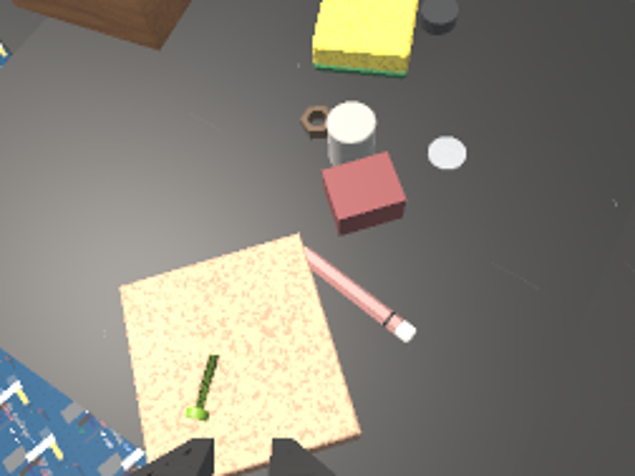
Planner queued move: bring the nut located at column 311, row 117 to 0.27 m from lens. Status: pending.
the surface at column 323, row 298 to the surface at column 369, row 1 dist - 0.21 m
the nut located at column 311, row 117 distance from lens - 0.37 m
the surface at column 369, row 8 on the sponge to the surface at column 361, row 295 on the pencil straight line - 0.2 m
